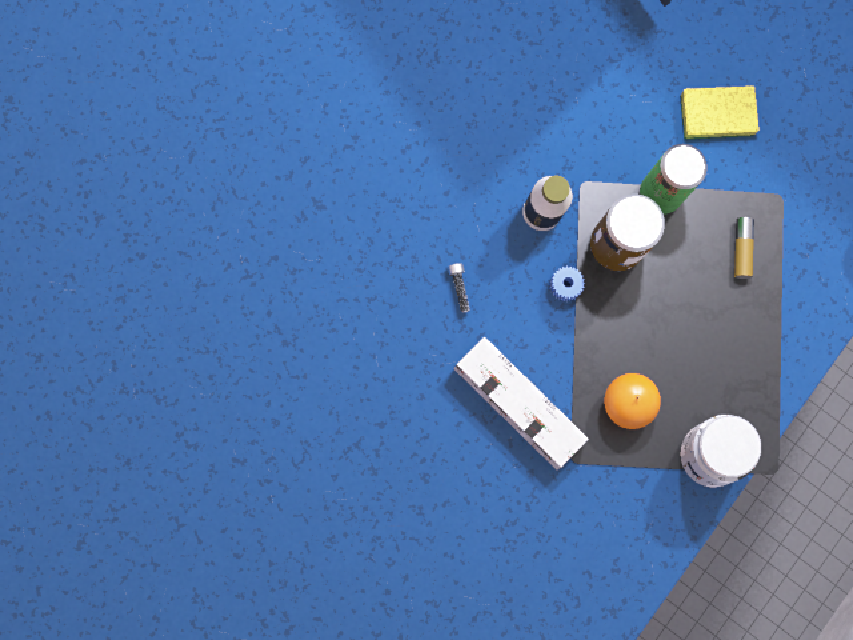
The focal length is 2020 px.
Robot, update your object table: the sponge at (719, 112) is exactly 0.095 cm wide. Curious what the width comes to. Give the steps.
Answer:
0.095 cm can't be right, so I'll go by the picture.
Depth ~ 239.9 cm
Edge pixels: (718, 88), (720, 136)
Span in the image = sqrt((720 - 718)**2 + (136 - 88)**2) = 48 px
Physical span = depth * span in the image / focal length = 239.9 * 48 / 2020 = 5.7 cm
